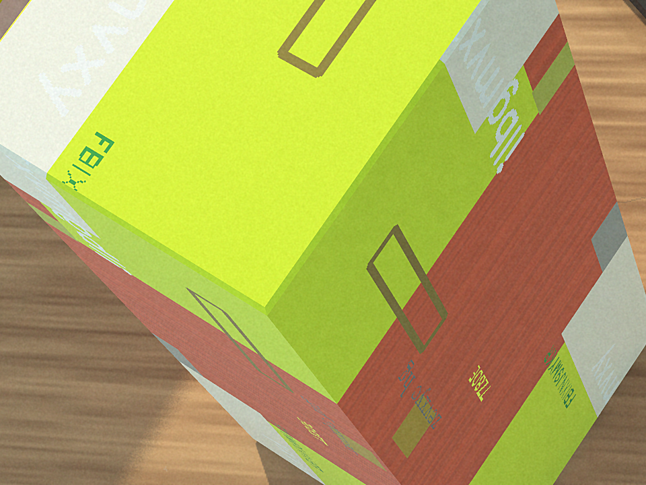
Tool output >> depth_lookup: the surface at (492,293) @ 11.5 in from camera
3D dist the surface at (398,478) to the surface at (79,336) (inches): 4.6
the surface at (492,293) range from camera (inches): 11.5
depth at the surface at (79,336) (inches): 15.6
